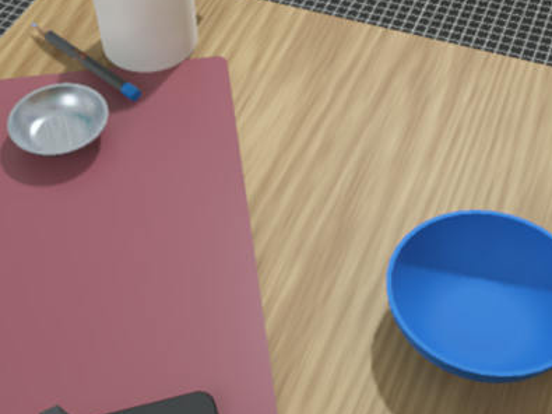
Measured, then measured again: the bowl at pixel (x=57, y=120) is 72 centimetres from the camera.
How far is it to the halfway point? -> It works out to 36 centimetres.
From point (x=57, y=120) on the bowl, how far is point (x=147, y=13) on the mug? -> Straight-line distance, point (x=57, y=120) on the bowl to point (x=147, y=13) on the mug: 11.1 centimetres.
